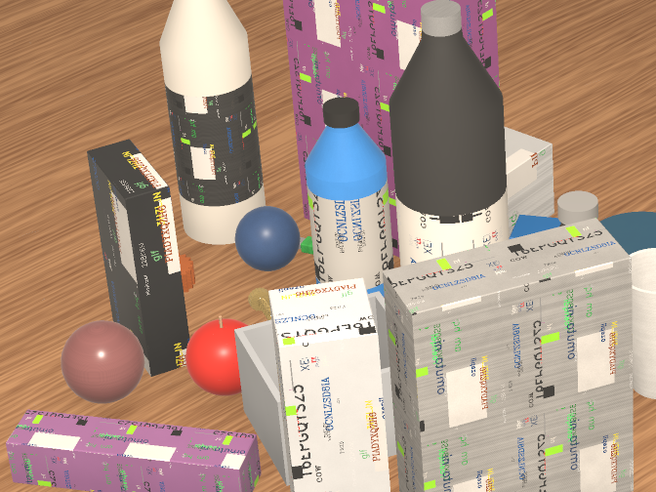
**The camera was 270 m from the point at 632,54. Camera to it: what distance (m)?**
It looks closer to 2.28 m, so I'd double-check that 270 m.

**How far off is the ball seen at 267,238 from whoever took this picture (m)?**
1.96 m

